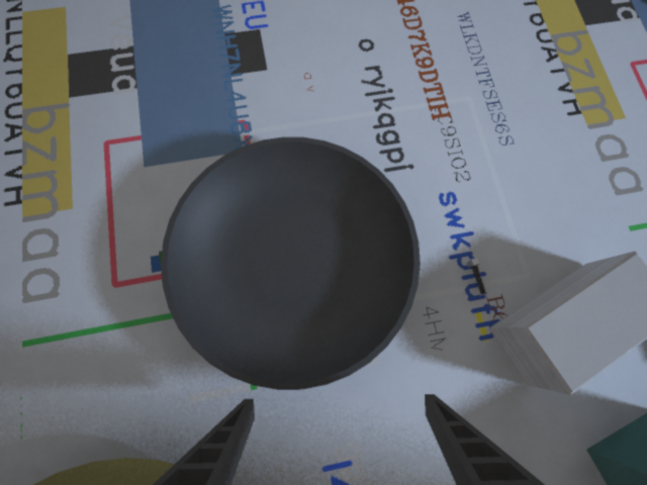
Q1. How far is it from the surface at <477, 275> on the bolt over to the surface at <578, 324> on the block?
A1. 2 inches.

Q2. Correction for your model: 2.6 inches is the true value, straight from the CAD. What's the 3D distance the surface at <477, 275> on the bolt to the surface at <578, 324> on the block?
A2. 2.6 inches.

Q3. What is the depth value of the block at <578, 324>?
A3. 8.5 inches.

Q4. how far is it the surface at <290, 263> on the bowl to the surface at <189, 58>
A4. 7.7 inches.

